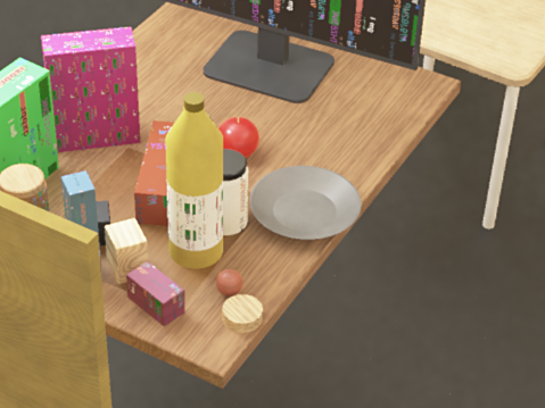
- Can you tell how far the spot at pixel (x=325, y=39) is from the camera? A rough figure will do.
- 2.5 meters
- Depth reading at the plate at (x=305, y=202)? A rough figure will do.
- 2.3 meters
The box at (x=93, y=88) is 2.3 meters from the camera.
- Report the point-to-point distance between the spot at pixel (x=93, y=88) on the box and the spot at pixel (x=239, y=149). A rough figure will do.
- 0.3 meters
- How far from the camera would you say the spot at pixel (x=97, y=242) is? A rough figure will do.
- 1.5 meters
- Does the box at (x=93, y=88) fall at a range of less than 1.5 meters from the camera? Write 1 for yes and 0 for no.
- 0
